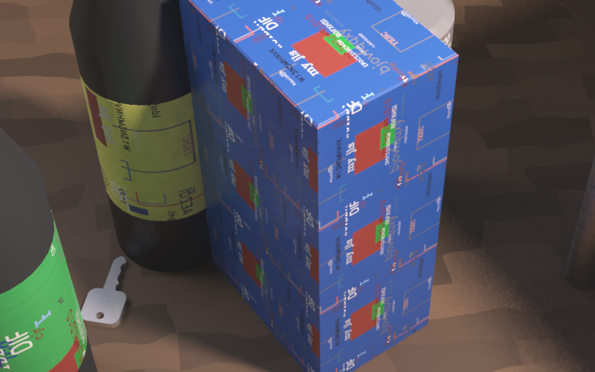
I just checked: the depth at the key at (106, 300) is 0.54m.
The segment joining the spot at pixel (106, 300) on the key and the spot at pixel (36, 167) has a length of 0.141m.
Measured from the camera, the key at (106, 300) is 0.54m away.
